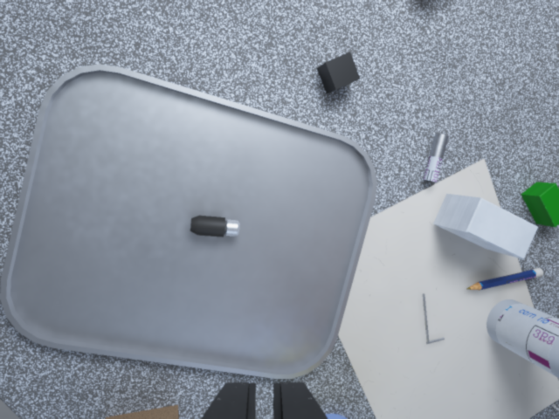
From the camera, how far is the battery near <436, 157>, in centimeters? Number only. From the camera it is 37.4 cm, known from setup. 37.4
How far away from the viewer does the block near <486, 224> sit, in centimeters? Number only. 34.9
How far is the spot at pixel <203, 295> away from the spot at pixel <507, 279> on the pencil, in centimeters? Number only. 29.7
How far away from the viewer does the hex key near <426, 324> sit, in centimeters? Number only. 40.1
